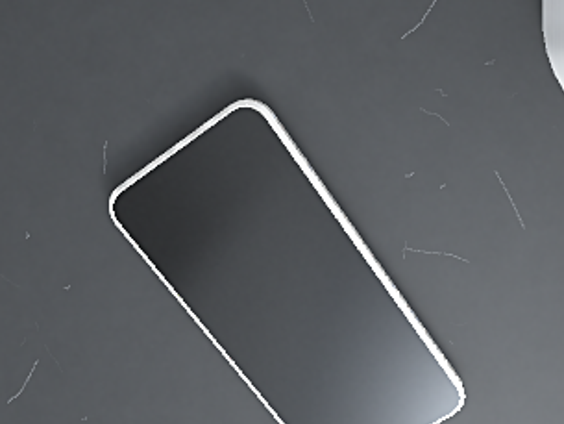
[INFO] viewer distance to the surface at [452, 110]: 23cm
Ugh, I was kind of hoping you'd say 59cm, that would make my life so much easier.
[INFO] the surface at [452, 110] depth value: 23cm
